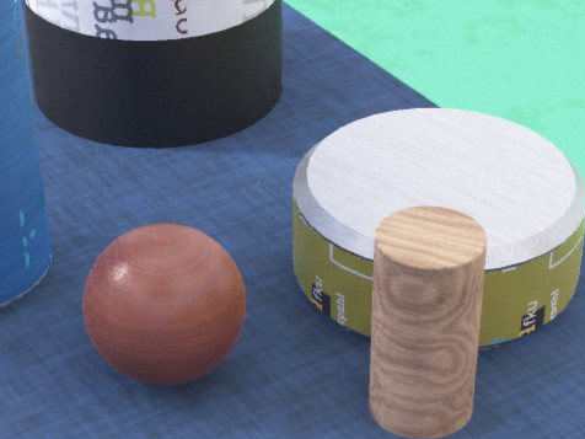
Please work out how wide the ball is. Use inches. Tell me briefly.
The true width of the ball is 1.6 in.
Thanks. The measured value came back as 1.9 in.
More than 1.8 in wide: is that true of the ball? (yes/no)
Yes
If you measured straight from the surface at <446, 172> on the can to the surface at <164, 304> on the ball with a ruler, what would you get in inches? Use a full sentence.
A straight line from the surface at <446, 172> on the can to the surface at <164, 304> on the ball would be 4.5 in long.
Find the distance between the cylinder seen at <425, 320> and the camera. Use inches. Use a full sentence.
The distance between the lens and the cylinder seen at <425, 320> is 16.6 in.
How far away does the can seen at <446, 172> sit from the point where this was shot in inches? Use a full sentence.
The camera sees the can seen at <446, 172> at a depth of 19.5 in.
